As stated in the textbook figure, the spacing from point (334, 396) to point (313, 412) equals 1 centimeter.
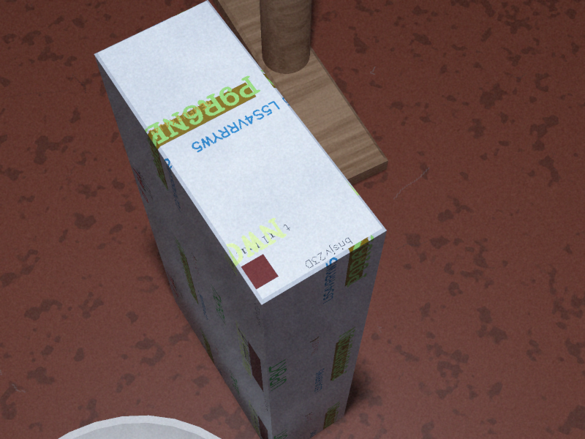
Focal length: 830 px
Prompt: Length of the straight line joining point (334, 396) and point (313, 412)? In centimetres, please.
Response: 1

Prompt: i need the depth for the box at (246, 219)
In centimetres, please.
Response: 19.3

